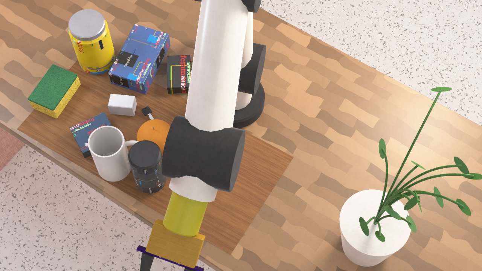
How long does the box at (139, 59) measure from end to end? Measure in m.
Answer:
0.15 metres
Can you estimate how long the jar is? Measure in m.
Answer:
0.15 metres
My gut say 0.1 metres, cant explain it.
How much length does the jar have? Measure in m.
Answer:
0.15 metres
